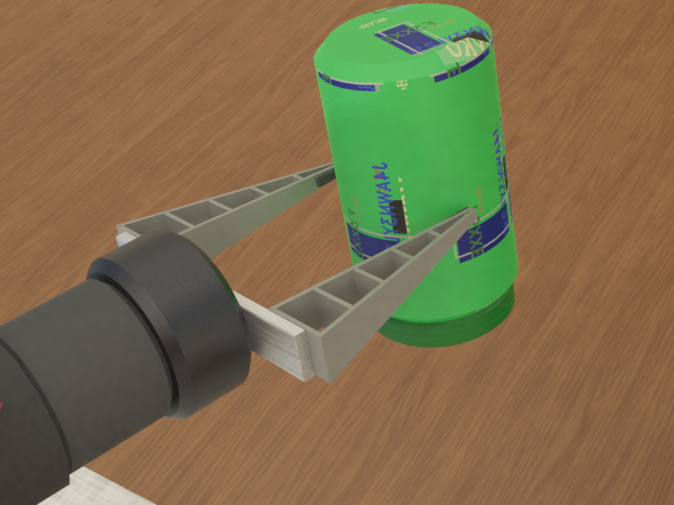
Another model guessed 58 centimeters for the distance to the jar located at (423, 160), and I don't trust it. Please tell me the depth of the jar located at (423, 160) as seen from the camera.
54.5 centimeters

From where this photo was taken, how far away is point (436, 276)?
57.5 centimeters

